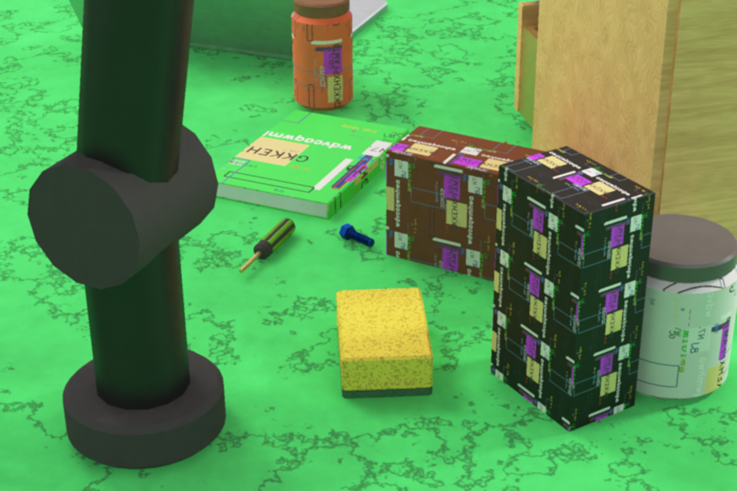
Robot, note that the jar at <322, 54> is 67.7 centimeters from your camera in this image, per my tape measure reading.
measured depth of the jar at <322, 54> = 67.7 centimeters.
